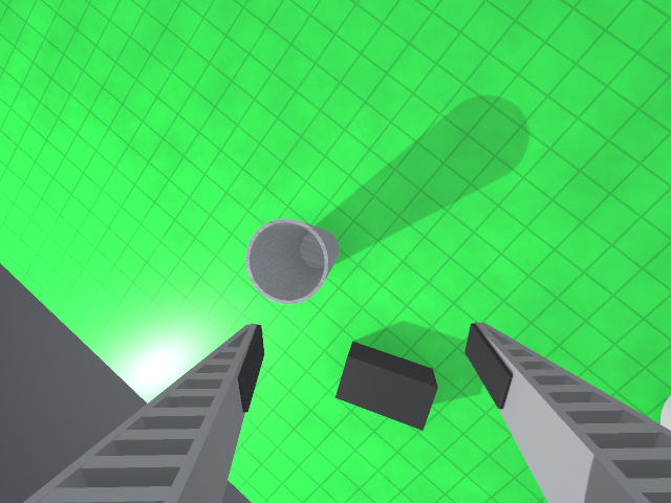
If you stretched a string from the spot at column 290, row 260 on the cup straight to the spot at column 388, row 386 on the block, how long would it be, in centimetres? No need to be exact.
About 15cm.
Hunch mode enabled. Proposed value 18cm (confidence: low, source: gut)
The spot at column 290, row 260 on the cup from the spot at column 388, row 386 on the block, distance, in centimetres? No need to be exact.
approx 15cm
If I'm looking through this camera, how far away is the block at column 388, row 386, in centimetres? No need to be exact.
I'd estimate 29cm.
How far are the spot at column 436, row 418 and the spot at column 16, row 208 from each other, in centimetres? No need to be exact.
About 59cm apart.
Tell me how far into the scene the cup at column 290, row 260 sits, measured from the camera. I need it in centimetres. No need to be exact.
About 31cm from the camera.
